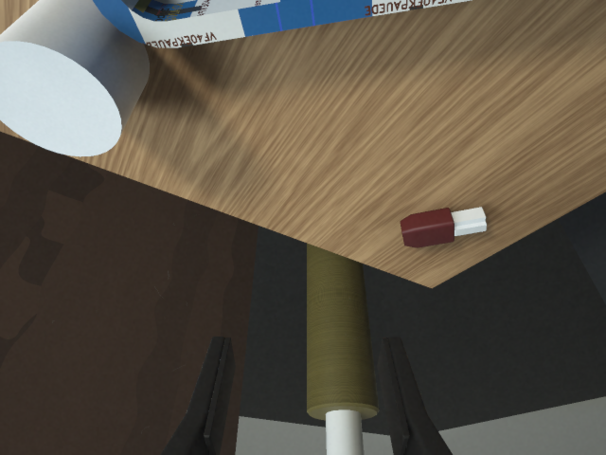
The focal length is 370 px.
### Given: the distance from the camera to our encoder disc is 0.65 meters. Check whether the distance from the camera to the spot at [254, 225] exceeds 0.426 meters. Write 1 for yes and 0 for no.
1

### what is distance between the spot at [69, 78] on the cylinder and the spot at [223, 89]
I get 0.051 meters.

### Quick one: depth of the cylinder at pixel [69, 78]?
Estimated at 0.098 meters.

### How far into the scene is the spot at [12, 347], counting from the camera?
Looks like 0.393 meters.

